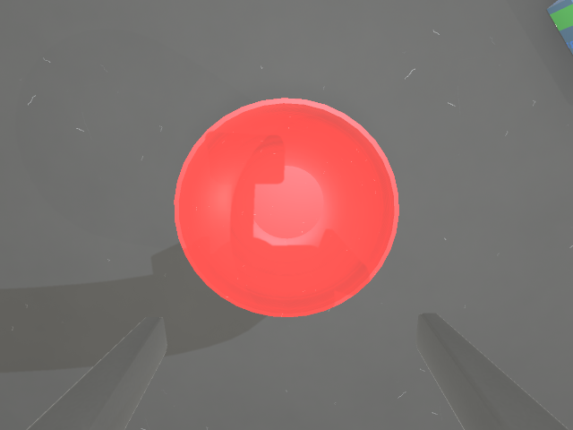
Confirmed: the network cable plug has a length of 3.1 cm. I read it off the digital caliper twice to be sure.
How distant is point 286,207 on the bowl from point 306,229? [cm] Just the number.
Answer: 2.5
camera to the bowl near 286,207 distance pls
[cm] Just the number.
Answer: 25.6
